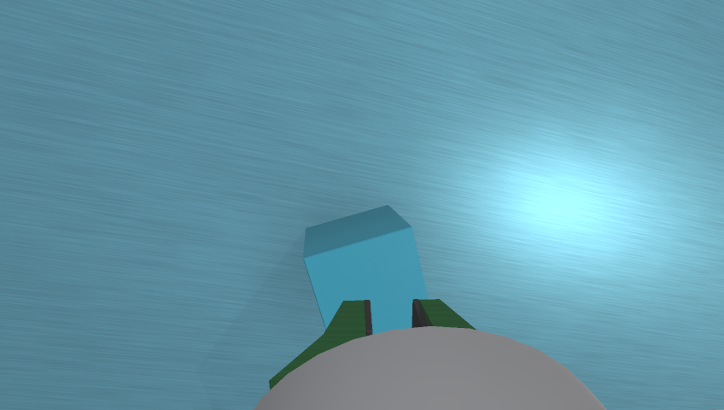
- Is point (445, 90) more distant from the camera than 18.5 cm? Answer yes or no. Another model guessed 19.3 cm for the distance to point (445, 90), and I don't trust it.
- no
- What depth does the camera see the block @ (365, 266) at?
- 12.6 cm
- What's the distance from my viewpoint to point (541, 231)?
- 18.2 cm
